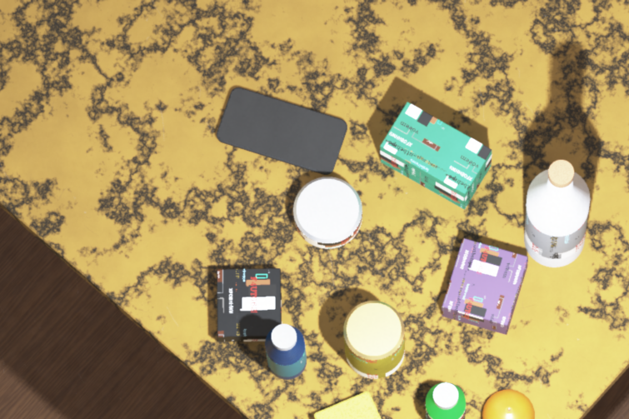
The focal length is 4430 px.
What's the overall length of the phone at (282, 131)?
15 centimeters

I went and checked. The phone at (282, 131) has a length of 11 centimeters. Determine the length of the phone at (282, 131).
11 centimeters

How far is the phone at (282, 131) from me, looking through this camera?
399 centimeters

